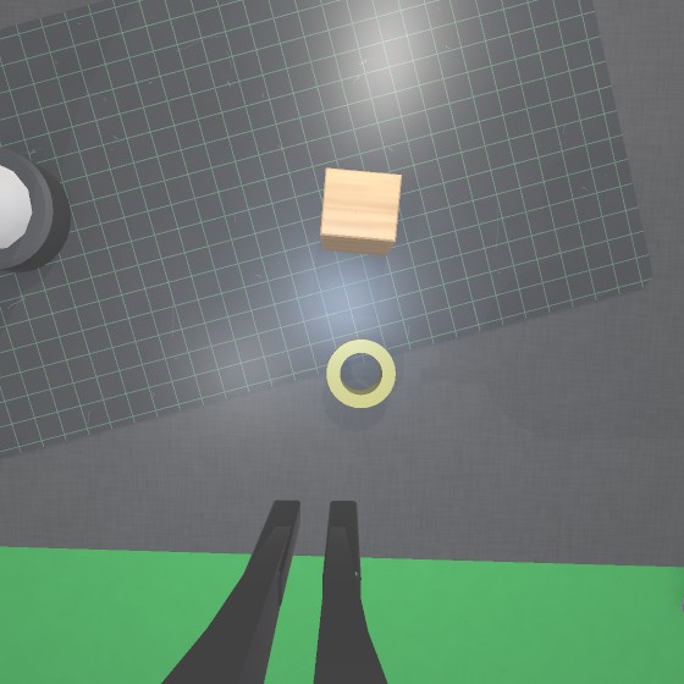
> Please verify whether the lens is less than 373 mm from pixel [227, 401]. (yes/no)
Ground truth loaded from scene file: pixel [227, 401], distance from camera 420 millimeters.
No.
